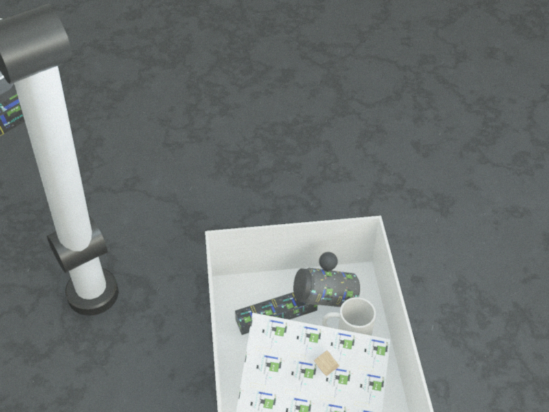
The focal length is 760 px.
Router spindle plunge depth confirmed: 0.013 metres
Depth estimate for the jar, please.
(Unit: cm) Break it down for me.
Actual size ≈ 15.0 cm
Edge pixels: (293, 284), (360, 291)
Size in the image = sqrt((360 - 293)^2 + (291 - 284)^2) = 67 px
Distance from the camera = focal length * actual size / size in the image = 760 * 15.0 / 67 = 170.1 cm
